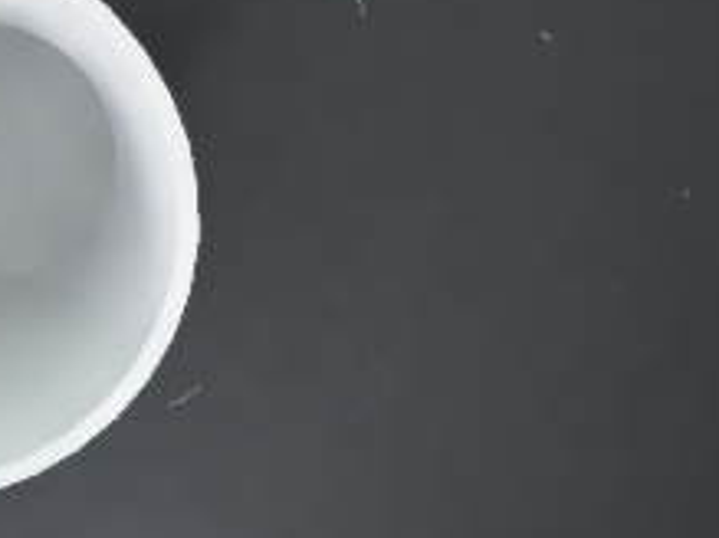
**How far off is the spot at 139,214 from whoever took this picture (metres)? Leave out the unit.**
0.21

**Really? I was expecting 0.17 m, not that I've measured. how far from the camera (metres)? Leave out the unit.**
0.21

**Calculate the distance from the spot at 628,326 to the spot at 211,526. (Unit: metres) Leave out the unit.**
0.11

